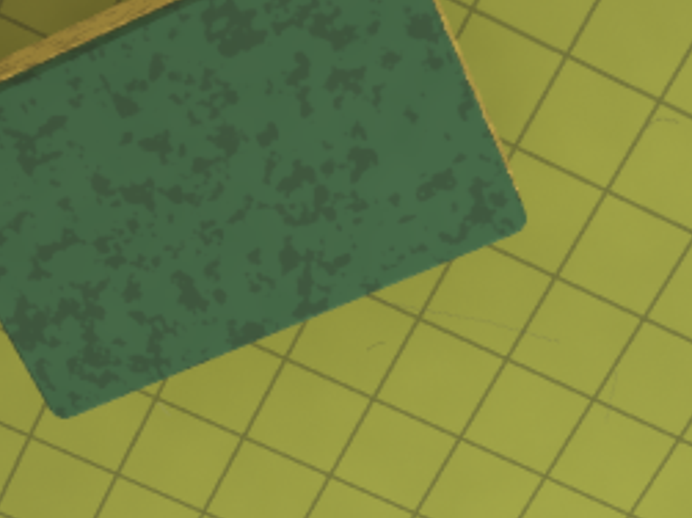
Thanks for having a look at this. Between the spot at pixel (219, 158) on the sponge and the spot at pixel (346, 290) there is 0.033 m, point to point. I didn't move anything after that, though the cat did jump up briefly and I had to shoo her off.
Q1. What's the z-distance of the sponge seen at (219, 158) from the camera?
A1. Approx. 0.275 m

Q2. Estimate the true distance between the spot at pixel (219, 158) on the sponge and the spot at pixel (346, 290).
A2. 0.033 m

